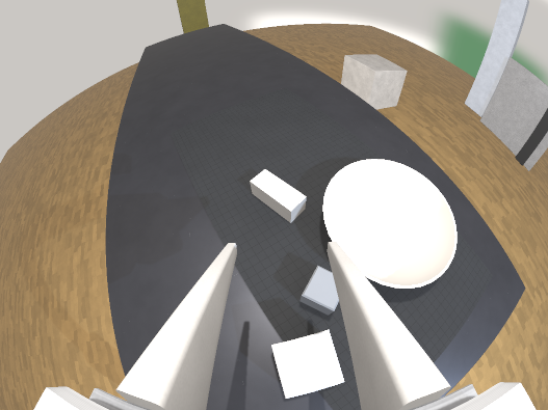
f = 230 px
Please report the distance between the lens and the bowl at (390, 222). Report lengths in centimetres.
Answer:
approx. 24.6cm
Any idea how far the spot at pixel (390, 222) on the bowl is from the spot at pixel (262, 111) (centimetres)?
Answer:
approx. 29.4cm
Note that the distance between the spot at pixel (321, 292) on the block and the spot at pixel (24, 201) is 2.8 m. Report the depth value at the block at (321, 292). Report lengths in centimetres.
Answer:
approx. 18.4cm
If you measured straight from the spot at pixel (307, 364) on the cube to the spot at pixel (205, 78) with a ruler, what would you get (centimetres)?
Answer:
approx. 64.9cm
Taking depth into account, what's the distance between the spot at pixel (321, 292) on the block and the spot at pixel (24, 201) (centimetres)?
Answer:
280cm
